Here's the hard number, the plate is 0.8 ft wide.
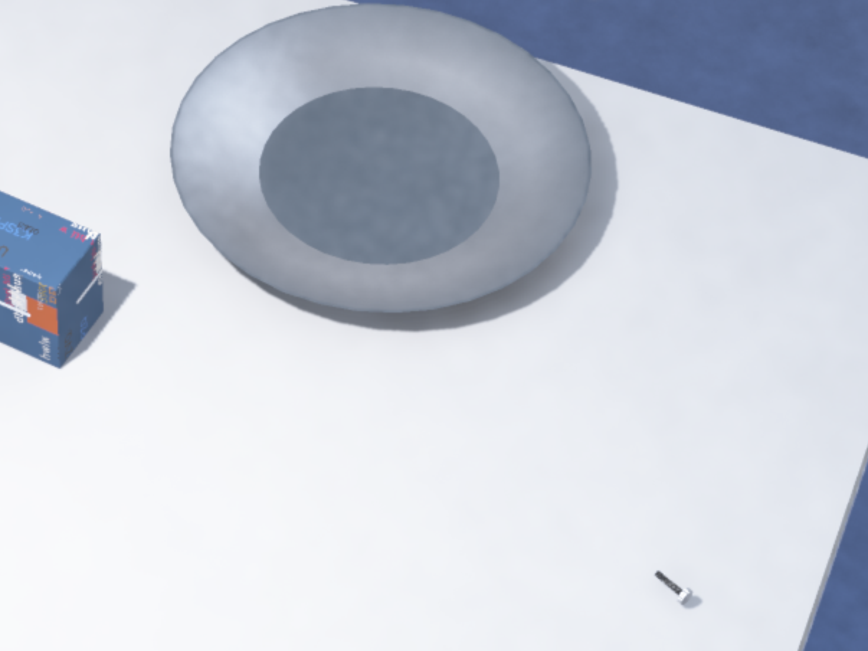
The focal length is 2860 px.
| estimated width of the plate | 0.8 ft |
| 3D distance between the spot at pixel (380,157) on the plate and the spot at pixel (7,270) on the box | 0.9 ft |
